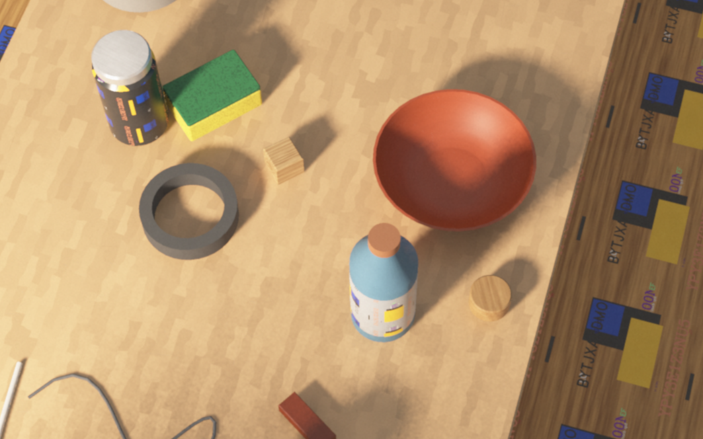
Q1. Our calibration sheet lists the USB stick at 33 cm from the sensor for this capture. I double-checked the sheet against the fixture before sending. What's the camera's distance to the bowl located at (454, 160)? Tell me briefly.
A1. The bowl located at (454, 160) sits about 160 cm away.

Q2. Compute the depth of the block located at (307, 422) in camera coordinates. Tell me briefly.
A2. About 145 cm from the camera.

